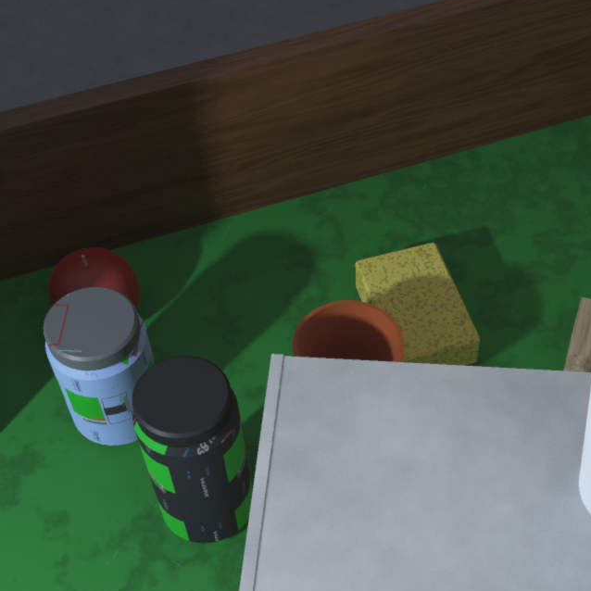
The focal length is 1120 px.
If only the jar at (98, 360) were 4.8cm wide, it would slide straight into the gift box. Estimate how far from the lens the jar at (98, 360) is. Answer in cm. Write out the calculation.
Actual span ≈ 6.8 cm
Endpoints: (58, 381), (151, 350)
Span in the image = √((151 - 58)² + (381 - 350)²) = 98 px
Depth = focal length × actual span / span in the image = 1120 × 6.8 / 98 = 77.7 cm
